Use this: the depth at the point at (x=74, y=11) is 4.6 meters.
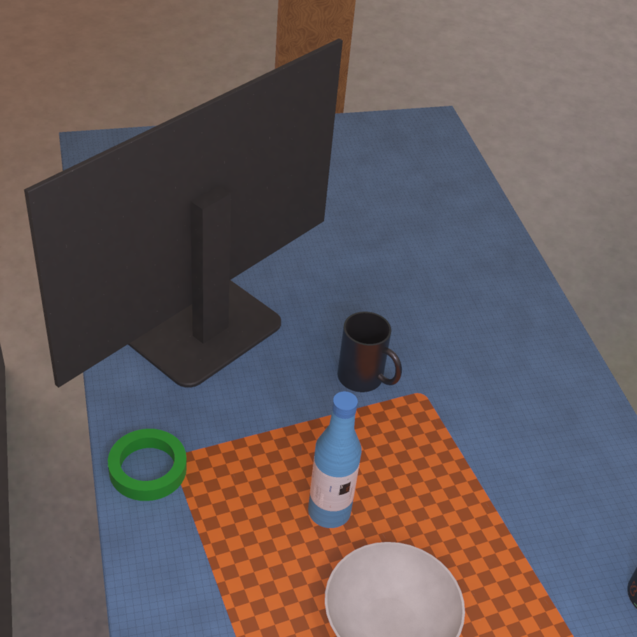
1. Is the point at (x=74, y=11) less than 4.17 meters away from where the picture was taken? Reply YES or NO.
NO.
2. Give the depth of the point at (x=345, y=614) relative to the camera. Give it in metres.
1.59 meters.
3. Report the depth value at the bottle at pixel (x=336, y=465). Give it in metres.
1.6 meters.
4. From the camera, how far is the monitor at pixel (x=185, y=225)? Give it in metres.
1.8 meters.
